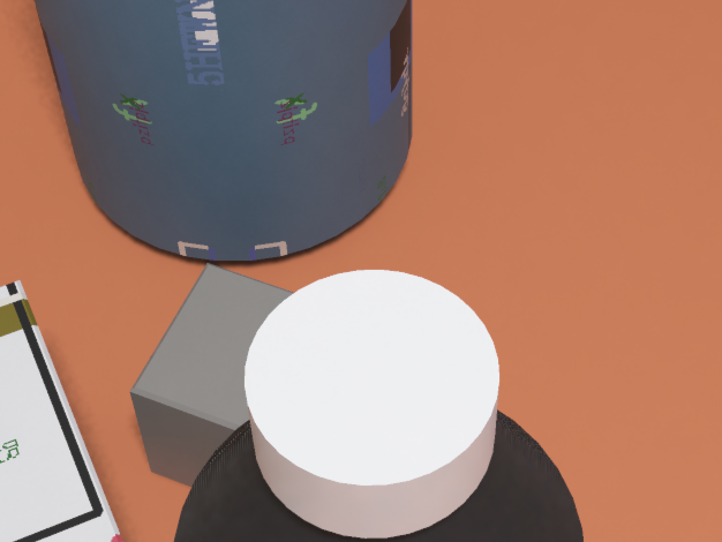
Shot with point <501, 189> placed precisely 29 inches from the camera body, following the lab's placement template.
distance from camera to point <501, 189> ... 29 inches.
